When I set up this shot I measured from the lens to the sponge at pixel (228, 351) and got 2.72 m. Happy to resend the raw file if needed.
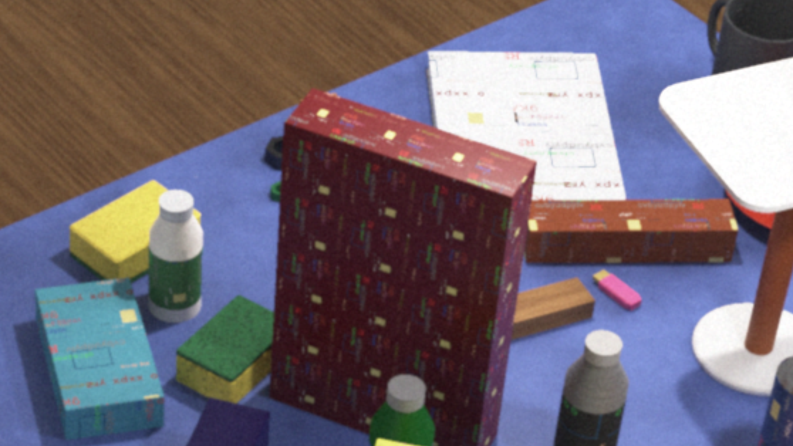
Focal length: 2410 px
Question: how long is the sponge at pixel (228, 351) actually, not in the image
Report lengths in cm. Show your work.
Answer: Distance = 272.0 cm (from the question)
Opposite edges: (193, 389), (273, 314)
Size in pixels = √((273 − 193)² + (389 − 314)²) = 110 px
True size = distance × size in pixels / focal length = 272.0 × 110 / 2410 = 12.4 cm
